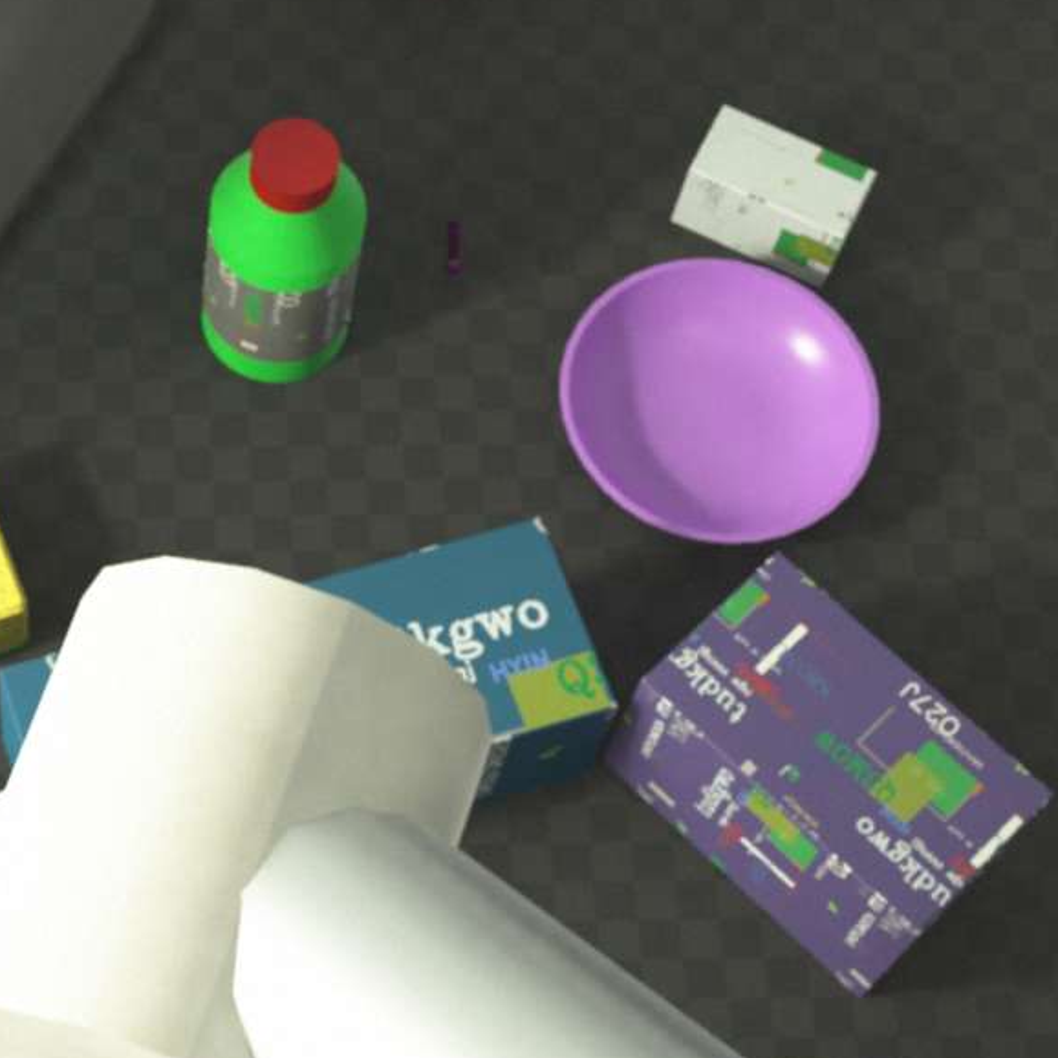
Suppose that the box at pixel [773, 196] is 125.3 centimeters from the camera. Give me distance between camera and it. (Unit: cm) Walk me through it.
Depth ≈ 125.3 cm (from the question)
There's nothing to calculate: the depth is 125.3 cm.
